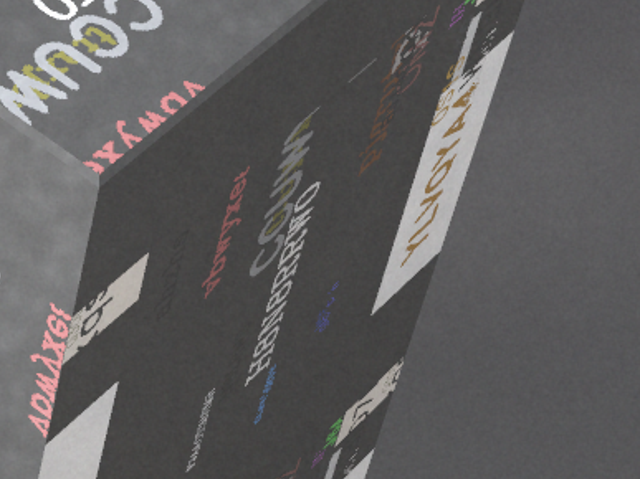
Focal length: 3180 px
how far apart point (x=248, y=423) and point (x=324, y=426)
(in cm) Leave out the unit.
3.4
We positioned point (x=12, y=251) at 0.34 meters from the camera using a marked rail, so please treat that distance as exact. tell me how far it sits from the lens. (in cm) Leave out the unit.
34
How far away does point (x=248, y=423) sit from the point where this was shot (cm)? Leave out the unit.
41.9
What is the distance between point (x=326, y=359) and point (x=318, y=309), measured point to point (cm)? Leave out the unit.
1.8
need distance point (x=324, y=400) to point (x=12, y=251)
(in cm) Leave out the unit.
11.1
